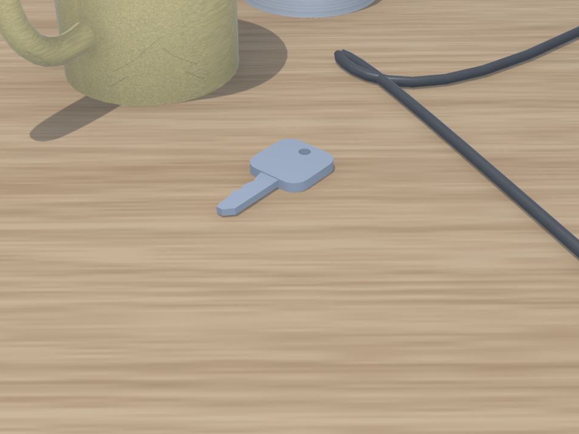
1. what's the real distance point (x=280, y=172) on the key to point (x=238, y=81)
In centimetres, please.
7
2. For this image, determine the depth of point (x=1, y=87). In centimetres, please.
36.8
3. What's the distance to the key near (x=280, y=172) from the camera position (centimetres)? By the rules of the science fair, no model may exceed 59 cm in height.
31.4
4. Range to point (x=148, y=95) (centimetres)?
35.3
